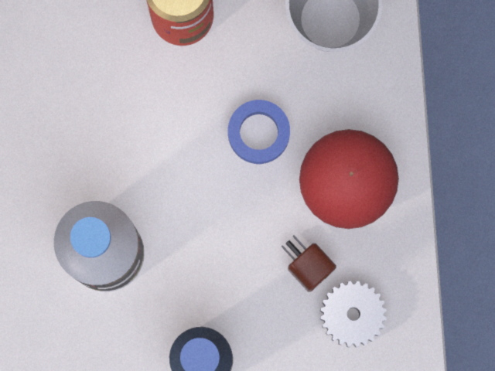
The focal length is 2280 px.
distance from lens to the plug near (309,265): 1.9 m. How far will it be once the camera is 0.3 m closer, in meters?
1.6
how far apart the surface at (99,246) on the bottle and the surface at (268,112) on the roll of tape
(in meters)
0.26
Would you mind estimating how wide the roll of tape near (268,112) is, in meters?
0.05
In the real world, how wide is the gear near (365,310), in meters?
0.05
